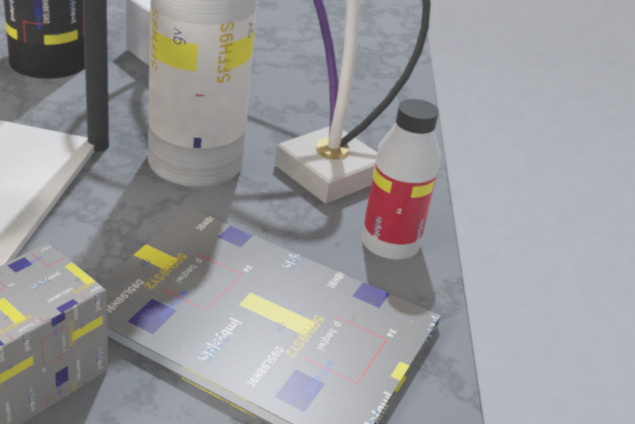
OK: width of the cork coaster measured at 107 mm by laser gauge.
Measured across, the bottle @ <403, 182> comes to 47 mm.
